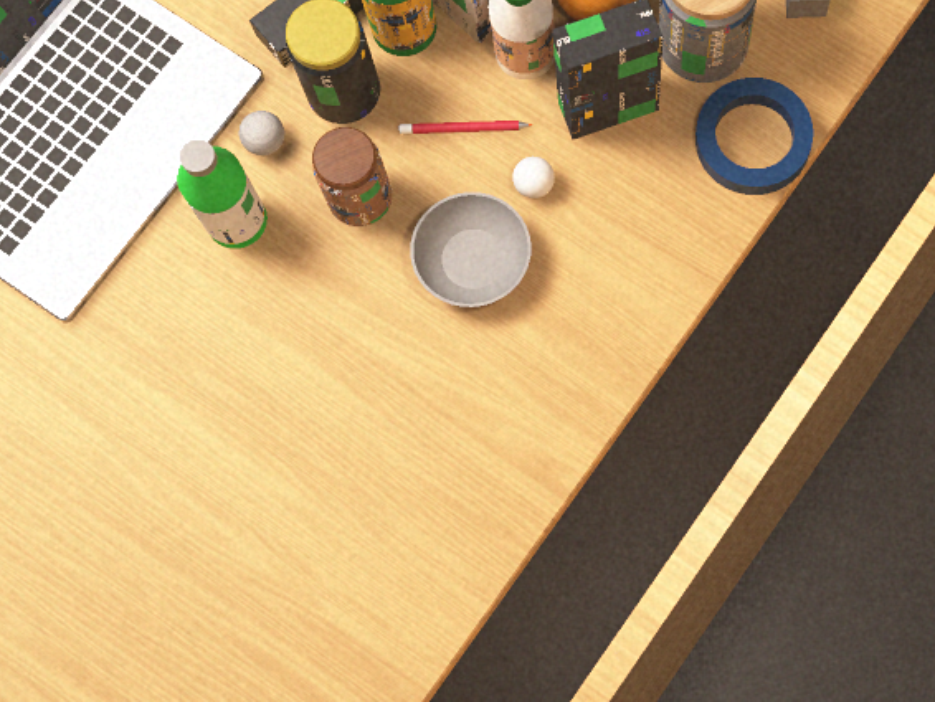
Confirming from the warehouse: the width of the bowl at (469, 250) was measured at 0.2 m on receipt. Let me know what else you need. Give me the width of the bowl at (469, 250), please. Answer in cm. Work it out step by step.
Physical span = 20.0 cm (your figure)
So the width is 20.0 cm.
